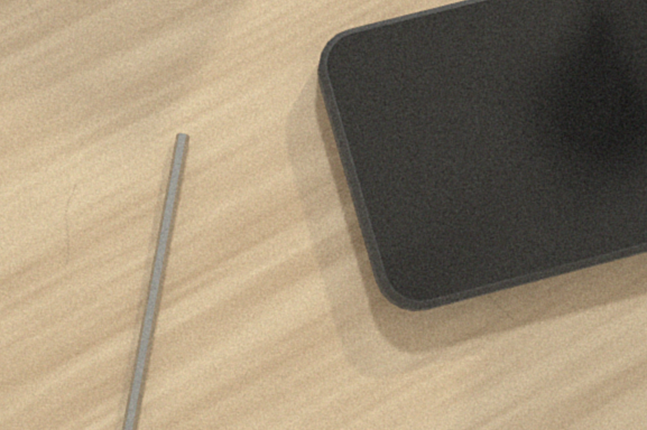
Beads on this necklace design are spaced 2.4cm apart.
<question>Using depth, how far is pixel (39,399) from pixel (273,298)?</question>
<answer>6.4cm</answer>
